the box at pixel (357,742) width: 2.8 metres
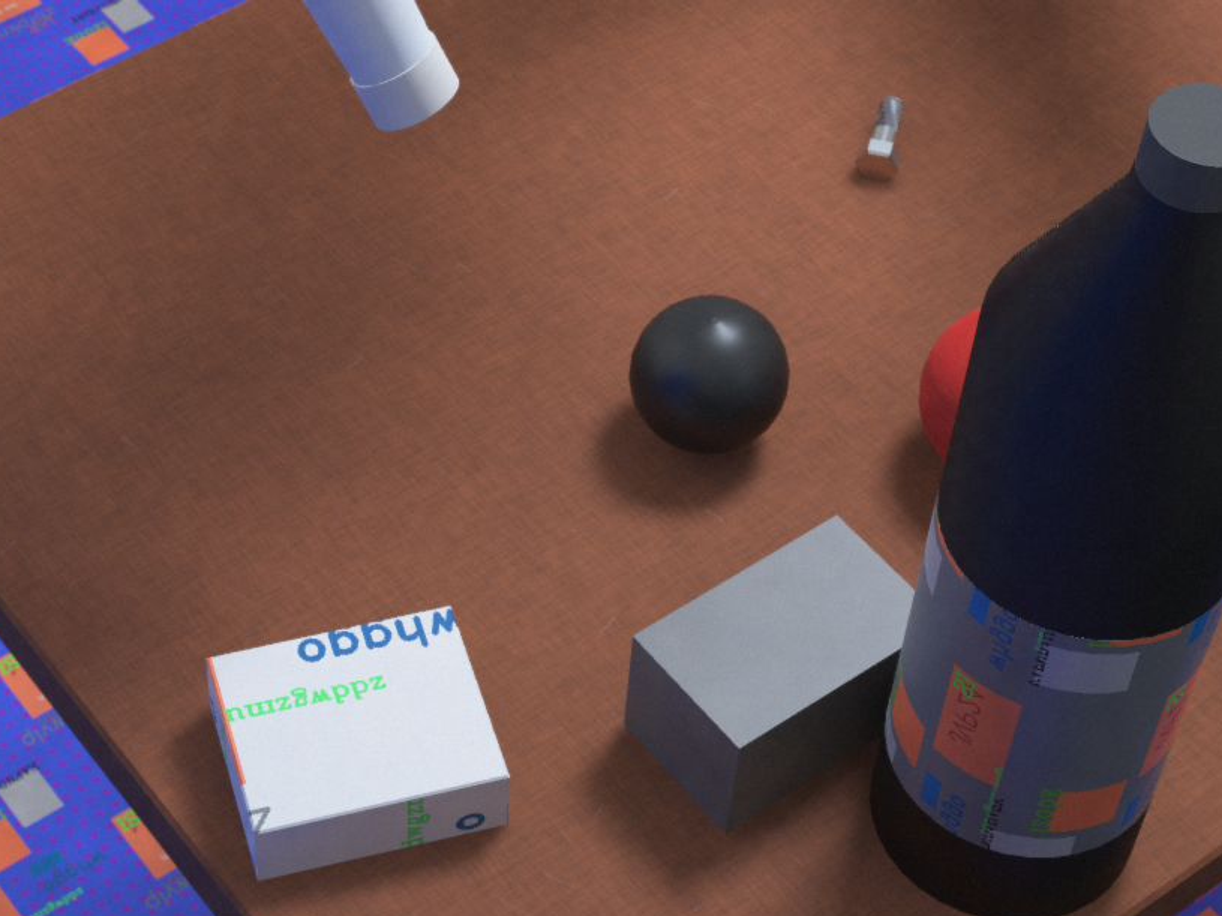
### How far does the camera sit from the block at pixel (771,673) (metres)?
0.91 metres

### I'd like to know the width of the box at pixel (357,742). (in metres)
That 2.8 metres doesn't fit this picture. I'd estimate 0.09 metres.

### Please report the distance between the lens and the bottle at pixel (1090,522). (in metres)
0.75 metres

